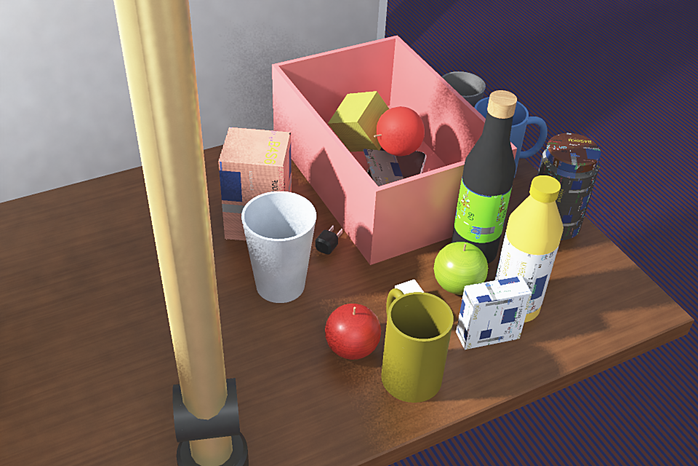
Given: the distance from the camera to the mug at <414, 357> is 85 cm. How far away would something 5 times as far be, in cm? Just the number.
425

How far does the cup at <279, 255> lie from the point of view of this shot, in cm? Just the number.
93.2

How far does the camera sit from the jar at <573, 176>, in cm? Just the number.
102.1

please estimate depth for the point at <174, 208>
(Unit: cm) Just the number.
54.7

